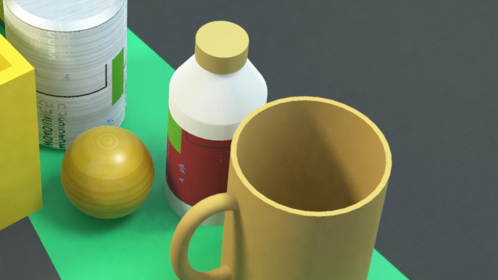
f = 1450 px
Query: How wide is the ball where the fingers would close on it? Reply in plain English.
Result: roughly 5.6 cm
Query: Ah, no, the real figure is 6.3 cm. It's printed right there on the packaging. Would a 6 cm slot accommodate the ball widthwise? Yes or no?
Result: no
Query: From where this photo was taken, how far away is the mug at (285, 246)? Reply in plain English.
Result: 89.1 cm.
